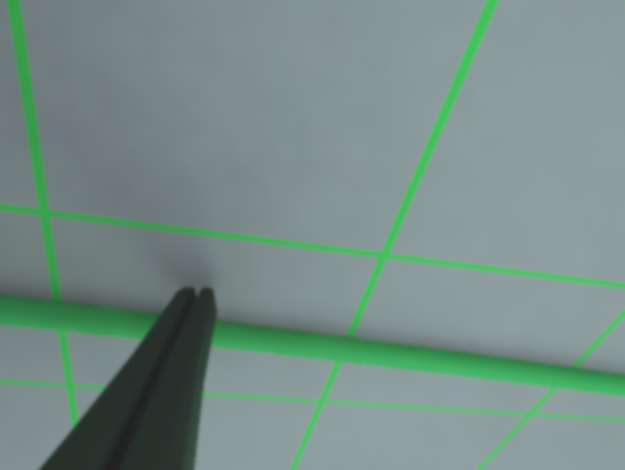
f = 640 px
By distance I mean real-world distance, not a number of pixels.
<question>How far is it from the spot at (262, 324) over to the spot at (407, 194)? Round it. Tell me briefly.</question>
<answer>About 4 centimetres.</answer>
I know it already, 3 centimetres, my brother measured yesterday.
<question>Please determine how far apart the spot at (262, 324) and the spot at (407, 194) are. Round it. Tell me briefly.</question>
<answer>It's 3 centimetres, as stated.</answer>
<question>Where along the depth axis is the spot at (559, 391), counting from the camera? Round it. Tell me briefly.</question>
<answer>10 centimetres from the camera.</answer>
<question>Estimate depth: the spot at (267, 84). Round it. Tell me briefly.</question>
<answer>Depth: 6 centimetres.</answer>
